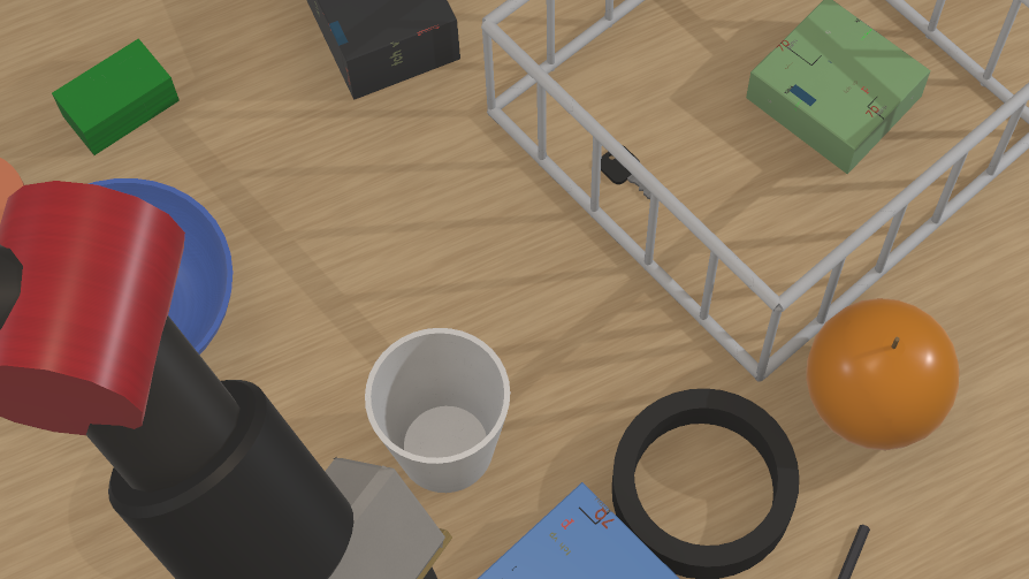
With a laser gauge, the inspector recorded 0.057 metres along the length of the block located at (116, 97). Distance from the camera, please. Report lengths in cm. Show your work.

Physical span ≈ 5.7 cm, as given
Opposite edges: (70, 125), (161, 67)
Span in pixels = sqrt((161 - 70)^2 + (125 - 67)^2) = 108 px
Focal length ≈ 1820 px
Depth = focal length * physical span / span in pixels = 1820 * 5.7 / 108 = 96.1 cm
